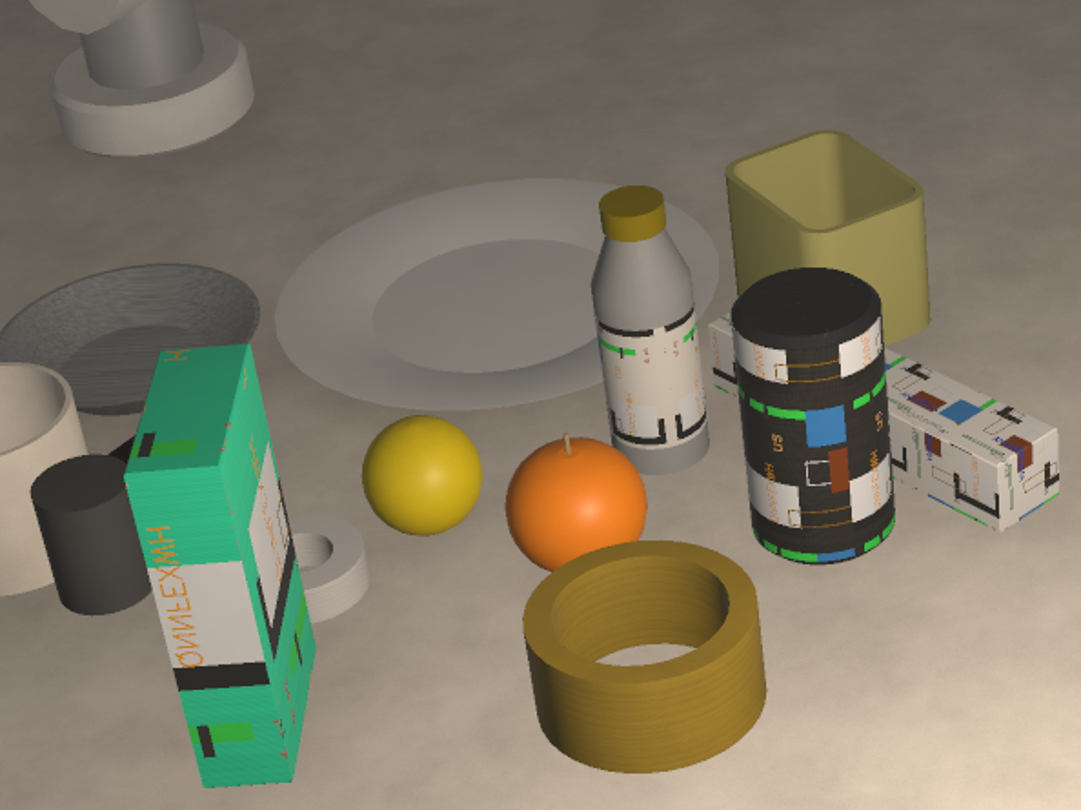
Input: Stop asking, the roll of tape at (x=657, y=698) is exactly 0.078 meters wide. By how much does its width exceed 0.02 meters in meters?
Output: That comes to 0.058 meters.
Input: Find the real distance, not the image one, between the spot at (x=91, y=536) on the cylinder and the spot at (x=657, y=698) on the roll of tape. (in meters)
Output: It comes to 0.237 meters.
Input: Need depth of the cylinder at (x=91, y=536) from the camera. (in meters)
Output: 1.028 meters from the camera.
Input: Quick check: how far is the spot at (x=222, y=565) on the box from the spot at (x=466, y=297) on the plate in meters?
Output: Straight line: 0.326 meters.
